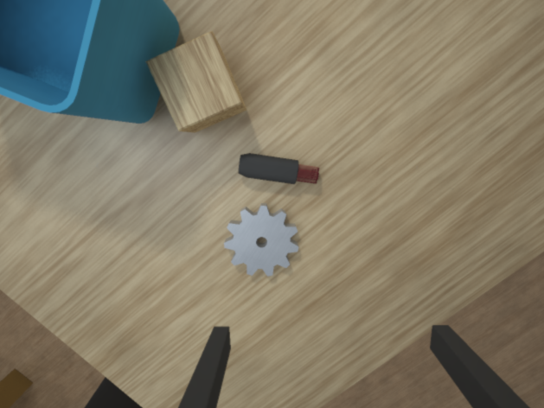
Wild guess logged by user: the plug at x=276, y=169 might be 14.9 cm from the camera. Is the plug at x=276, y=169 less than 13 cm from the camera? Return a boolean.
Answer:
False
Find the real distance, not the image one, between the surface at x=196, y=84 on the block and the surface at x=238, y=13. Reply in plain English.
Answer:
Estimated: 6.8 cm.
